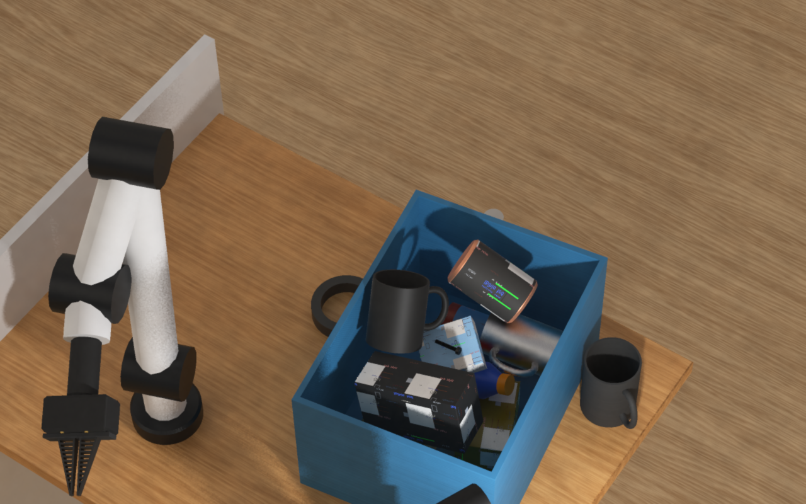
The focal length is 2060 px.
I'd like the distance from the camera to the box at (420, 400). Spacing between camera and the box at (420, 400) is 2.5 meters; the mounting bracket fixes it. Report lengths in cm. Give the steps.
Distance = 250.0 cm (given)
No estimate is needed, so the answer is 250.0 cm.
